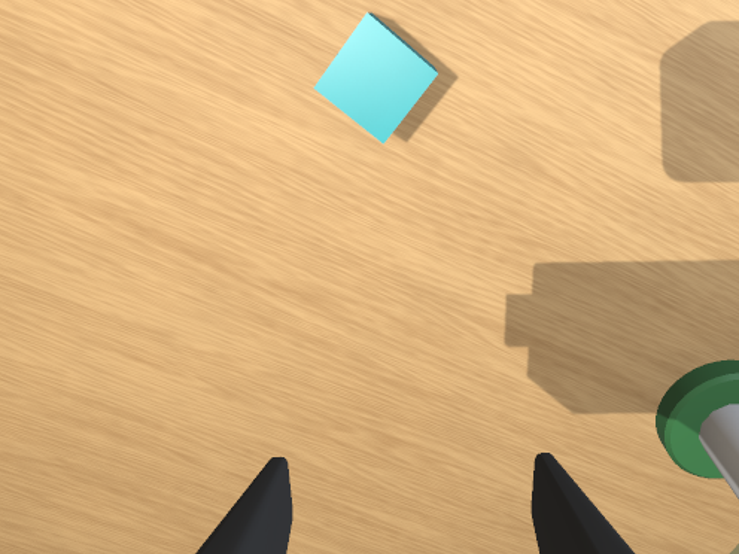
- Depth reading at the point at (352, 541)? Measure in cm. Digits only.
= 49.2
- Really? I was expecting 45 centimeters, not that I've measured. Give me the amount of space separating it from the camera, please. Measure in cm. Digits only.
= 49.2
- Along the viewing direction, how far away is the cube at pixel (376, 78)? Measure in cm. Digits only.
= 31.1
